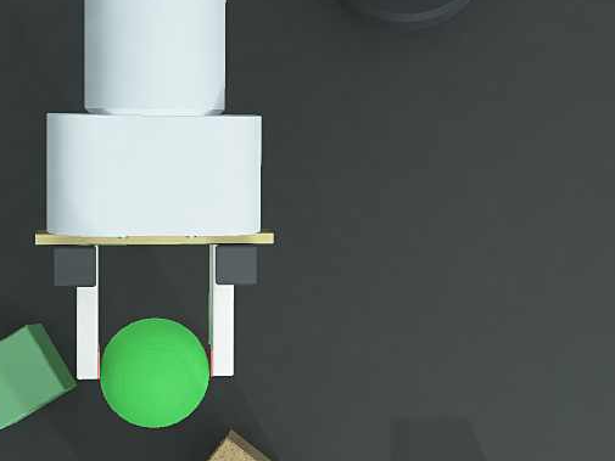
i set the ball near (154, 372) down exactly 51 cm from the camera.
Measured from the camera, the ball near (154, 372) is 51 cm away.
